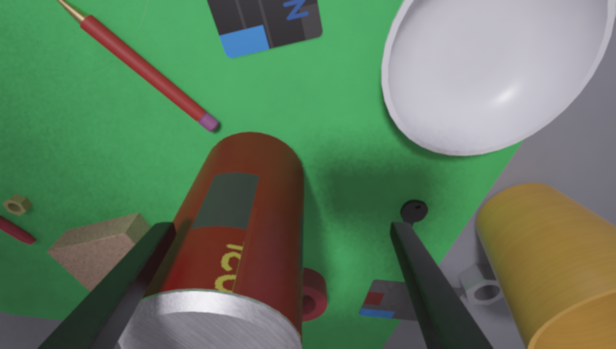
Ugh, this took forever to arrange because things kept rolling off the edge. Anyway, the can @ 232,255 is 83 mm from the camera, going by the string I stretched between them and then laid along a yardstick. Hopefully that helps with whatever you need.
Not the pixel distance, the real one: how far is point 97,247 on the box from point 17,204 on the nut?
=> 48 mm
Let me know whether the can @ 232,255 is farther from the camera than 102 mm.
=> No
